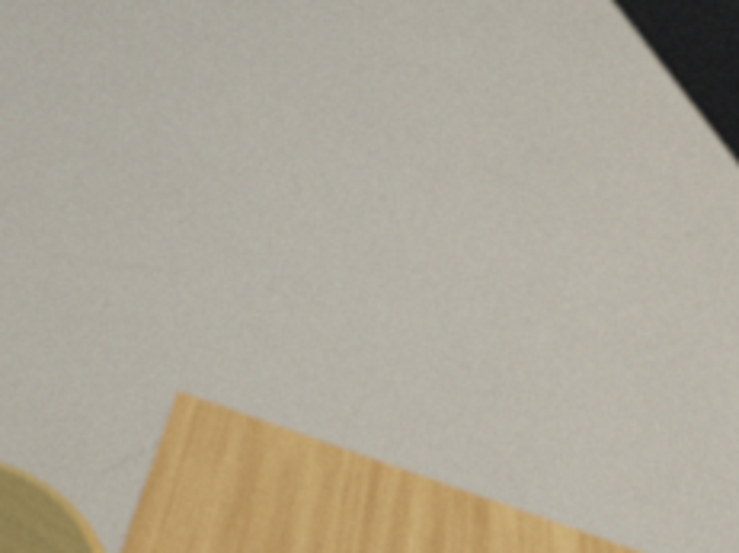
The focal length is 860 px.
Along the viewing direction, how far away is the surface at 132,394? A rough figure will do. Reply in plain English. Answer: About 28 cm.
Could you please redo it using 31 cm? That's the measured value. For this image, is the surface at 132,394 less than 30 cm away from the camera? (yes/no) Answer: no
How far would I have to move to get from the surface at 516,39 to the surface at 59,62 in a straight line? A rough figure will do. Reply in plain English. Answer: It comes to 33 cm.
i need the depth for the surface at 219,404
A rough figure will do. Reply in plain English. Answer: That's 32 cm.
